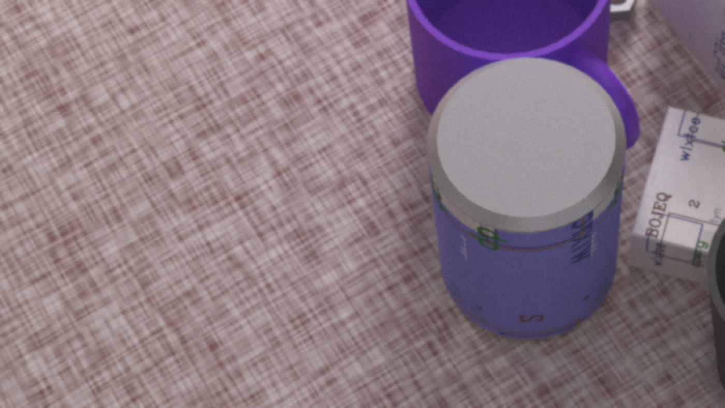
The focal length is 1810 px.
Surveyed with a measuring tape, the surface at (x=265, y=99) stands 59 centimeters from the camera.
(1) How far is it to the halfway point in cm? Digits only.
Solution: 29.5
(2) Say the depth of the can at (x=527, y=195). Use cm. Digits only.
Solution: 47.6
